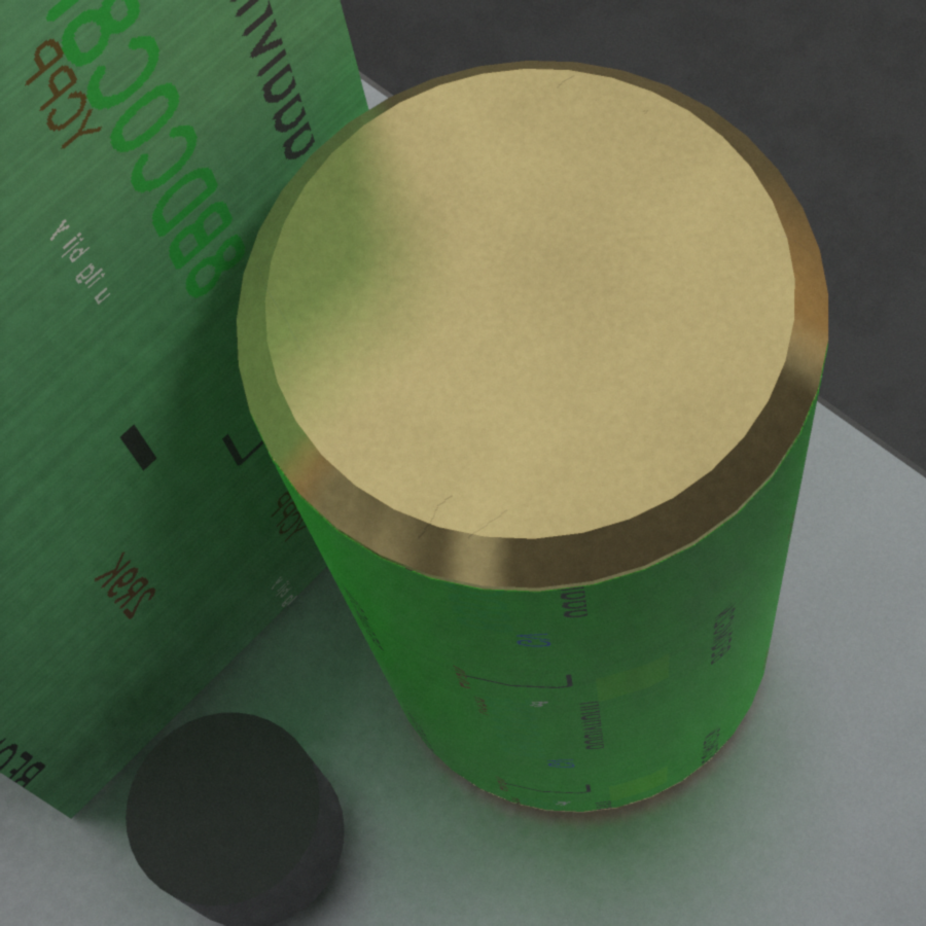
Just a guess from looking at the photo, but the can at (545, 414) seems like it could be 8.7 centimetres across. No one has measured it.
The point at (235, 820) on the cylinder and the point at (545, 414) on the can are 11.5 centimetres apart.
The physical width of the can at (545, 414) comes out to 6.5 centimetres.
